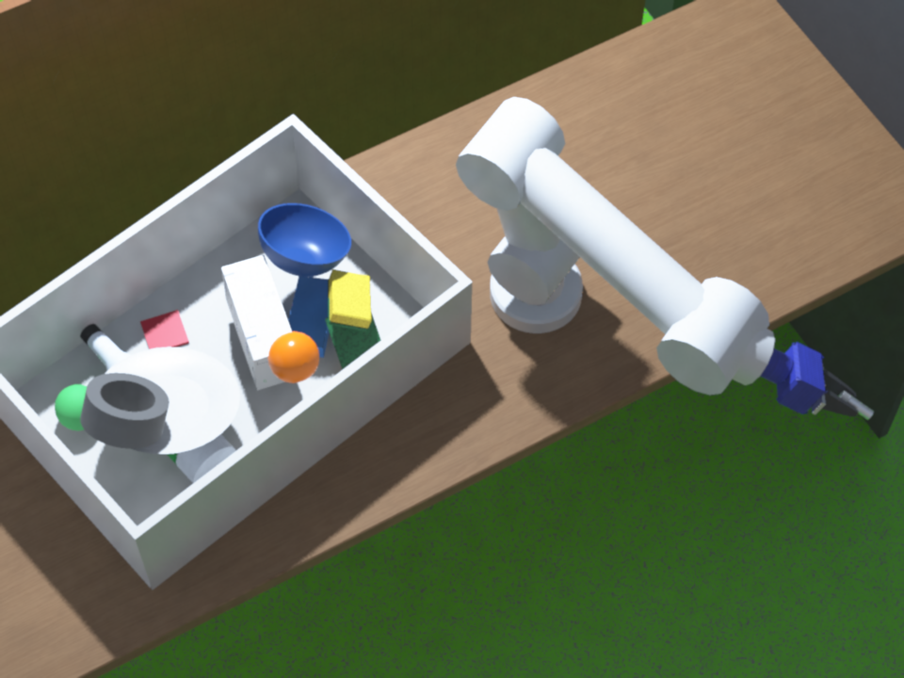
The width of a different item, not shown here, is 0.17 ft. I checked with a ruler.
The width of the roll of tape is 0.4 ft.
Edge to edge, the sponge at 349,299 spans 0.2 ft.
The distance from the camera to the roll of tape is 8.3 ft.
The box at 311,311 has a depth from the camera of 9.2 ft.
